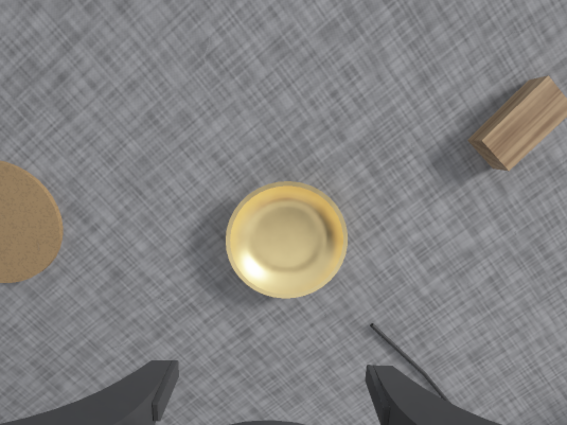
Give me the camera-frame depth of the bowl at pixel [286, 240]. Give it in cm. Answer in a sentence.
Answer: The distance between the lens and the bowl at pixel [286, 240] is 24.1 centimetres.
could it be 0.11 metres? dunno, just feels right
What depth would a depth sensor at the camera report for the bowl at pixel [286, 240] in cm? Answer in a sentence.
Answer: Seen from the camera, the bowl at pixel [286, 240] lies at a depth of 24.1 centimetres.
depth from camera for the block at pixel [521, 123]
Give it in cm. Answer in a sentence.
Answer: The range from the camera to the block at pixel [521, 123] is 21.7 centimetres.
